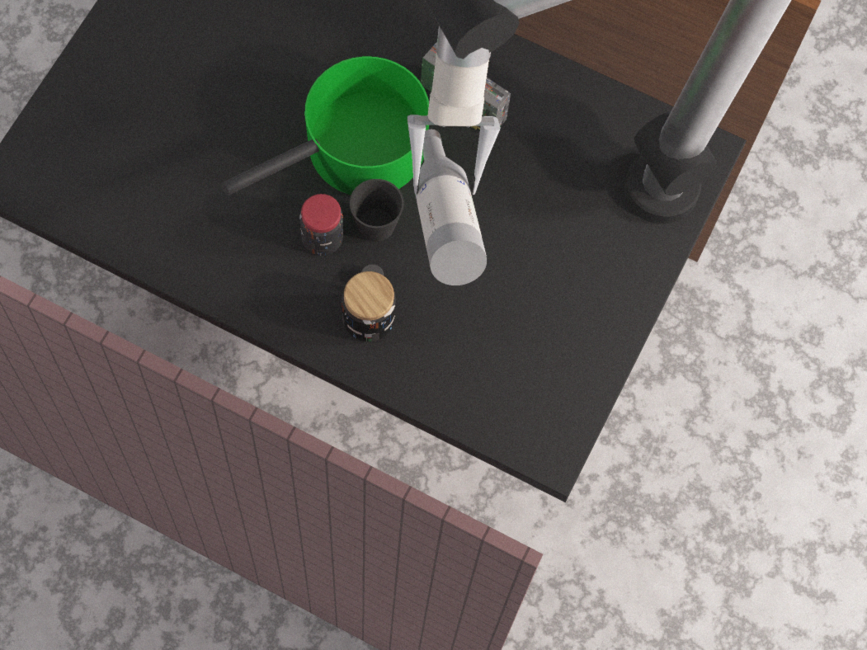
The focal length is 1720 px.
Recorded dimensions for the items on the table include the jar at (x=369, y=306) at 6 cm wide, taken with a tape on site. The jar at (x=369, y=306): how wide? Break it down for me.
Physical span = 6.0 cm (from the question)
There's nothing to calculate: the width is 6.0 cm.
